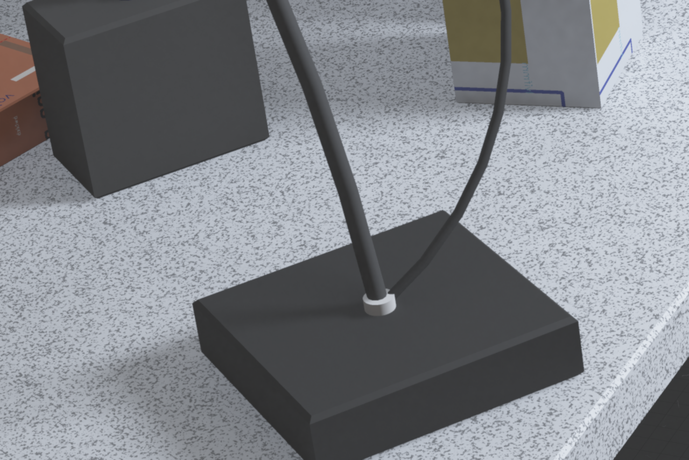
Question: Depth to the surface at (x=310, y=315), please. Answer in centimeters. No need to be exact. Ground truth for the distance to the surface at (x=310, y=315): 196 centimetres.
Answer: 196 centimetres

